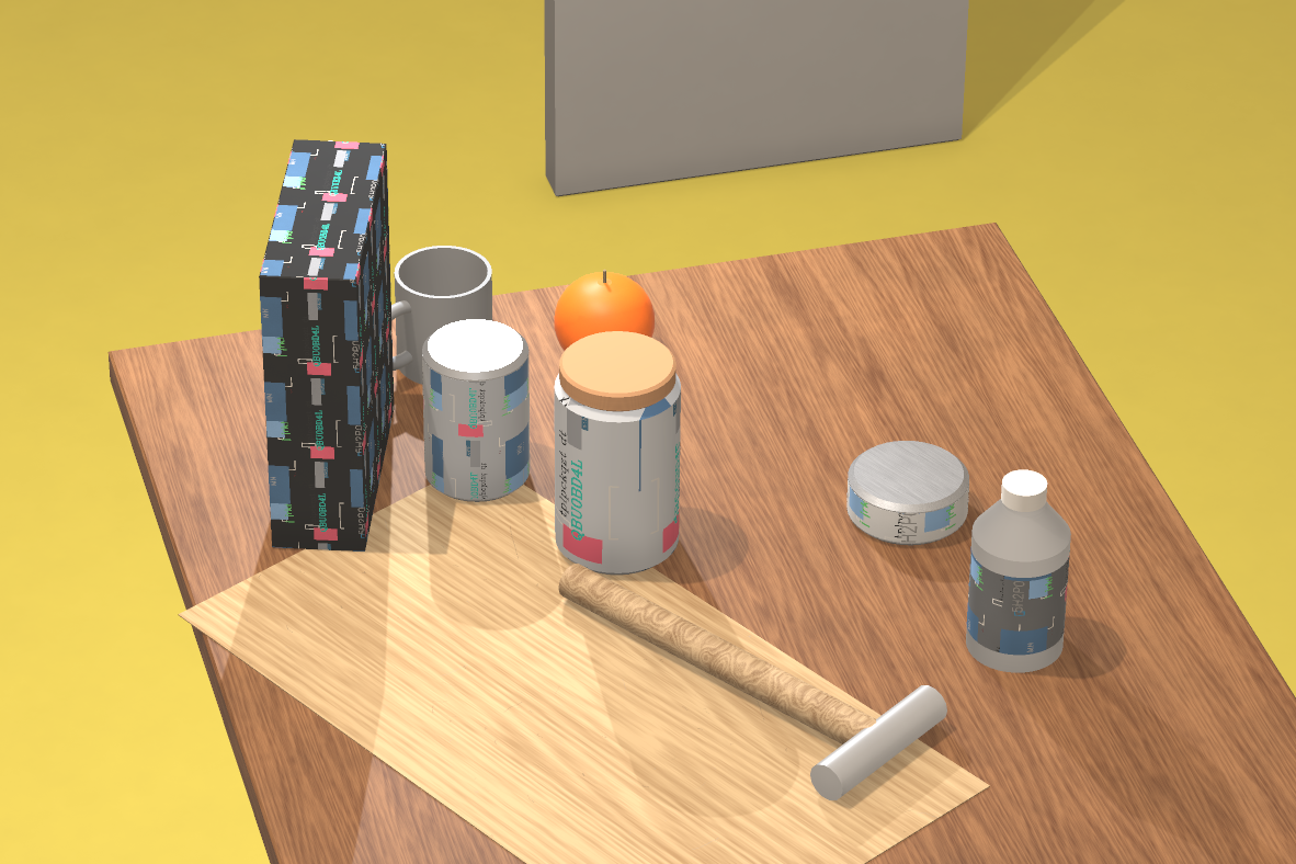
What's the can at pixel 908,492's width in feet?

0.3 feet

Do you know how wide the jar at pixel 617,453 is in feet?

0.3 feet

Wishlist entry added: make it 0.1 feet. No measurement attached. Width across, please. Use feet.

0.3 feet

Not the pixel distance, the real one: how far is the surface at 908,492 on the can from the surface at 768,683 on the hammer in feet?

0.7 feet

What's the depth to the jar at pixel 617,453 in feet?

10.5 feet

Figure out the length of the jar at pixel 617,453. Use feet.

0.6 feet

